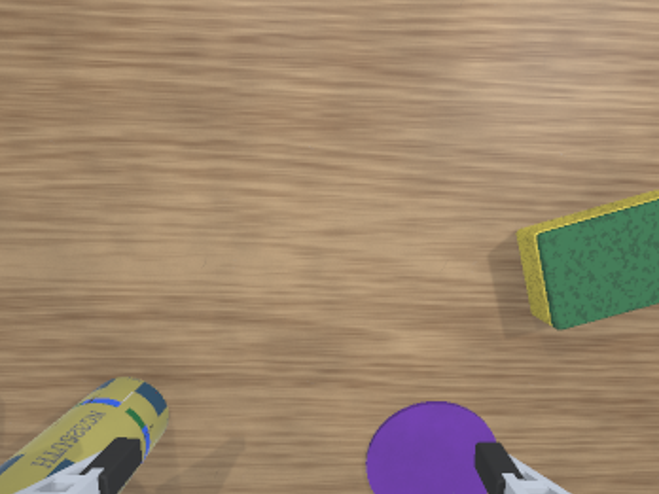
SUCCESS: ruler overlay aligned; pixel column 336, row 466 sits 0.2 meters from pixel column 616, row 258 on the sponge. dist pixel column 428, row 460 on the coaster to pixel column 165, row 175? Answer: 0.229 meters
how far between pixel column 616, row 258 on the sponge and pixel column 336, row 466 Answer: It's 0.2 meters.
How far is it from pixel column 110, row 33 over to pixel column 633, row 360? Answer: 0.343 meters
